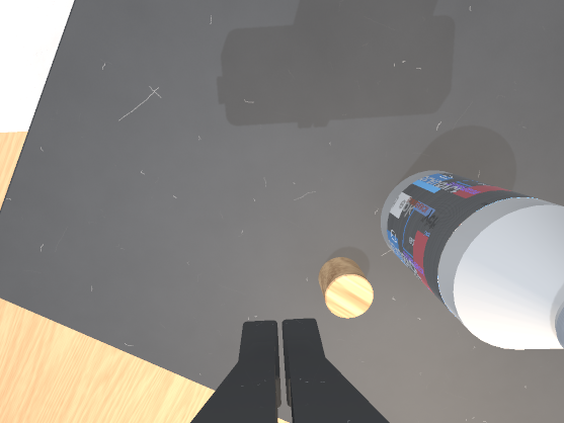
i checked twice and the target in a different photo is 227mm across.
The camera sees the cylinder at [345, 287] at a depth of 245mm.
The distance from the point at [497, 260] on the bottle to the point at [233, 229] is 167mm.
